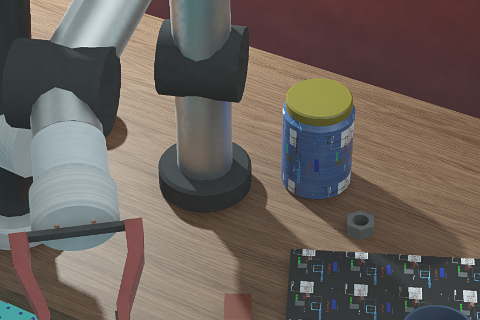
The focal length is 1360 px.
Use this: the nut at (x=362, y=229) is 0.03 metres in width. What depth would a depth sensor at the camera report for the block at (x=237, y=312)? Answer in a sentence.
The camera is separated from the block at (x=237, y=312) by 1.46 metres.
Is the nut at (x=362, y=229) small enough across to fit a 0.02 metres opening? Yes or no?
No
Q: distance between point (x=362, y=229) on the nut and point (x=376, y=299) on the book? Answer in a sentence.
The direct distance between point (x=362, y=229) on the nut and point (x=376, y=299) on the book works out to 0.11 metres.
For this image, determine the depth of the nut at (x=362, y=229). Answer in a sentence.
The distance between the lens and the nut at (x=362, y=229) is 1.55 metres.
